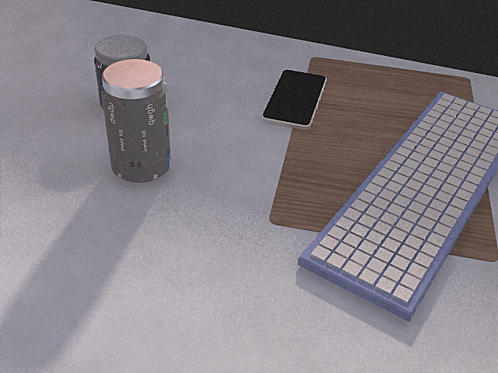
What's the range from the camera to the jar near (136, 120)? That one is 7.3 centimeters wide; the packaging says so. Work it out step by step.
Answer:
True span = 7.3 cm (your figure)
Edge pixels: (105, 122), (168, 118)
Span in the image = √((168 - 105)² + (122 - 118)²) = 63 px
Focal length ≈ 600 px
Distance = focal length · true span / span in the image = 600 · 7.3 / 63 = 69.5 cm
